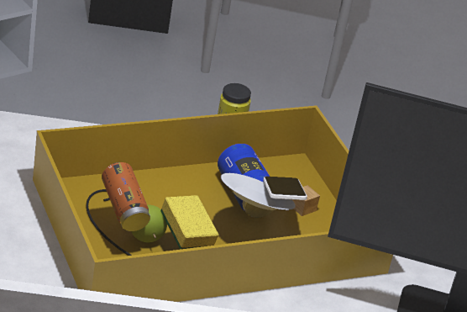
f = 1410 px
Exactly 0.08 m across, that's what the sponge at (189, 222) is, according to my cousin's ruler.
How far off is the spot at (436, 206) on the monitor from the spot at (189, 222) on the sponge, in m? 0.46 m.
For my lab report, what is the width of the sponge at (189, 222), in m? 0.08 m.
